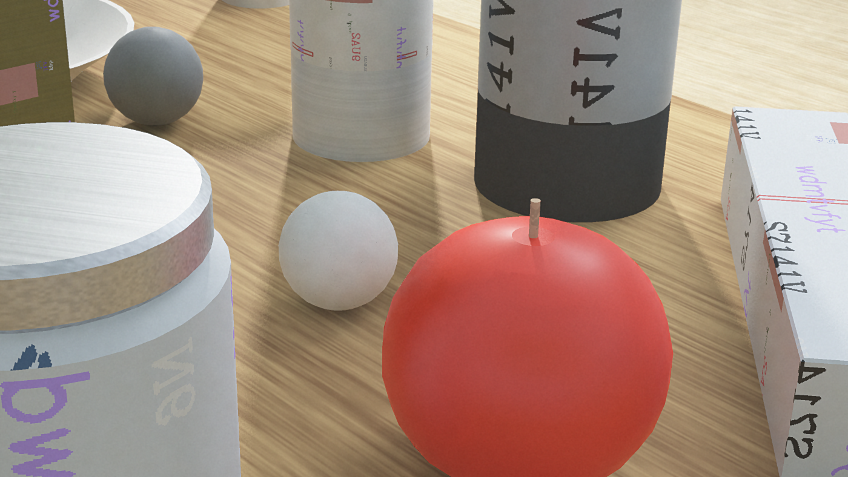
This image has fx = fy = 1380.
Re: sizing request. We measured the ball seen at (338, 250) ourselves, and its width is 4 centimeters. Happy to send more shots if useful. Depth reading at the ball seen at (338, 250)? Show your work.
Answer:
Actual span = 4.0 cm, as given
Edges: (278, 250), (397, 250)
Apparent span = 397 - 278 = 119 px
Distance from the camera = focal length · actual span / apparent span = 1380 · 4.0 / 119 = 46.4 cm
